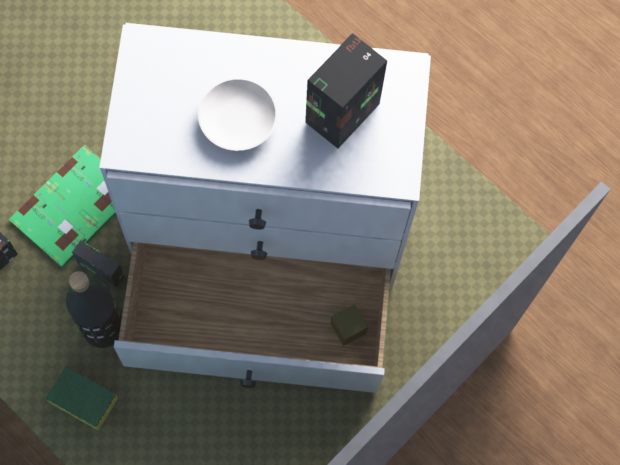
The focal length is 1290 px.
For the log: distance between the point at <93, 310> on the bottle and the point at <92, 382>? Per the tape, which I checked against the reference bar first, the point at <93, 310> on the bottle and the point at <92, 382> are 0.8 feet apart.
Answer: 0.8 feet.
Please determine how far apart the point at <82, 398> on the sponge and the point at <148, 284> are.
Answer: 1 foot.
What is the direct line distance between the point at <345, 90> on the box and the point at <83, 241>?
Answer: 3 feet.
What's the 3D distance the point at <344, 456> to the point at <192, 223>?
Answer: 1.9 feet.
